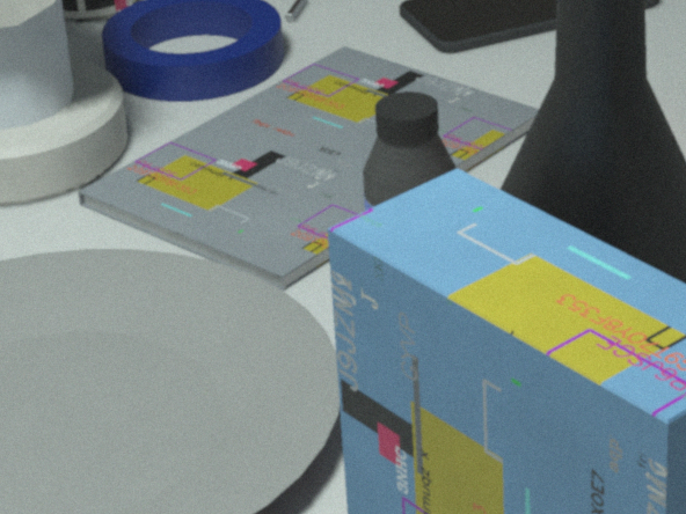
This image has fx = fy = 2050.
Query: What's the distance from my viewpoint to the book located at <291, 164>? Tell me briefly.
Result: The camera is separated from the book located at <291, 164> by 114.4 cm.
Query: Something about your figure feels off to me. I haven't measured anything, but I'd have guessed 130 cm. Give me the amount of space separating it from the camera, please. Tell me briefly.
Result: The depth of the book located at <291, 164> is 114.4 cm.
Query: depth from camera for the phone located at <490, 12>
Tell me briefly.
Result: The camera is separated from the phone located at <490, 12> by 130.6 cm.
